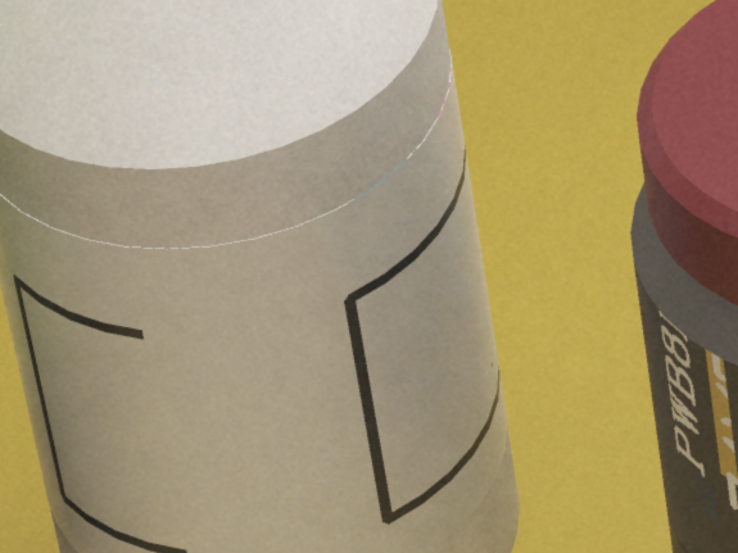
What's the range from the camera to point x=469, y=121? Around 905 mm
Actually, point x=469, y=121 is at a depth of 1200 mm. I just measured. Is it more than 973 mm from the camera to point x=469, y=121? Yep
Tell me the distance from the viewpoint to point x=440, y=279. Around 1054 mm
